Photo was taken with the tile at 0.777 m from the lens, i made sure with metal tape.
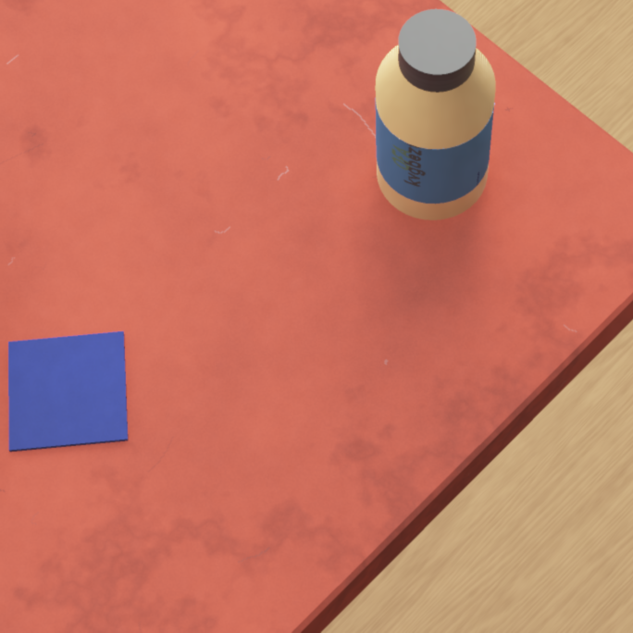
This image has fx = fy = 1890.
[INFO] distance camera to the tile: 0.777 m.
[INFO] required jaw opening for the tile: 0.048 m.
